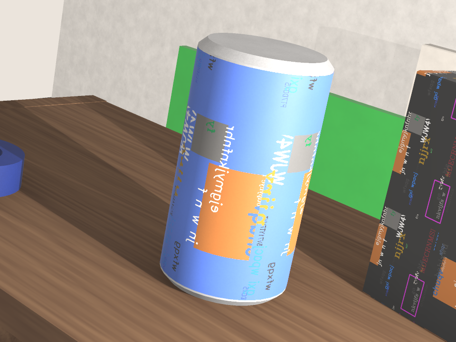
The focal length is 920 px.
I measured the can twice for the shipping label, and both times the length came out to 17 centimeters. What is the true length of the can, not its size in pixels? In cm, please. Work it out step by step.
Actual size = 17.0 cm, as given
Answer: 17.0 cm
